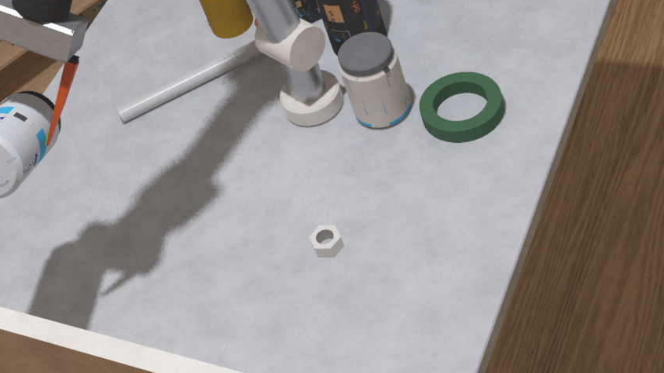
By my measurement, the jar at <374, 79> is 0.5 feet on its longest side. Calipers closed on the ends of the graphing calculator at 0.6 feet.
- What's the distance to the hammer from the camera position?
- around 7.1 feet
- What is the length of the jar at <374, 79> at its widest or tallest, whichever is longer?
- 0.5 feet
